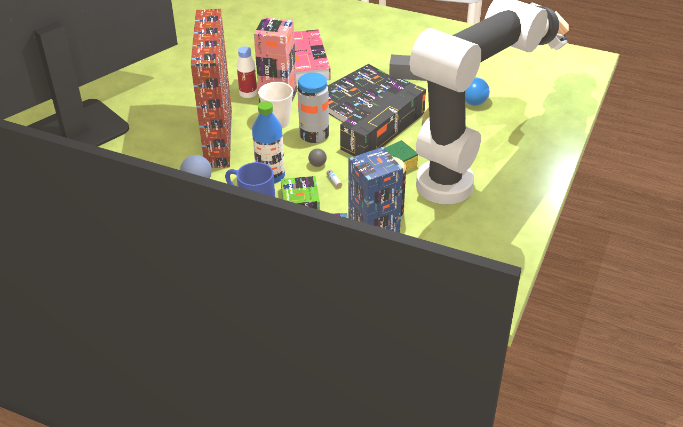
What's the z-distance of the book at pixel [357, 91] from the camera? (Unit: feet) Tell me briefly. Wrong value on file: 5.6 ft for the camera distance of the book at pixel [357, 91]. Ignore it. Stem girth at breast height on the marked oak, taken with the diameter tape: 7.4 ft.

Approximately 7.1 ft.

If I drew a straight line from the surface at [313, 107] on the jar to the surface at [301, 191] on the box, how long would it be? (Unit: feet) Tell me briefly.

That's roughly 0.7 ft.

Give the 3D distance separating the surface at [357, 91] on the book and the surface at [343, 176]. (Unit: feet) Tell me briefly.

roughly 1 ft

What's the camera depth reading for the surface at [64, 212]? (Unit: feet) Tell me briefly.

Looks like 5.6 ft.

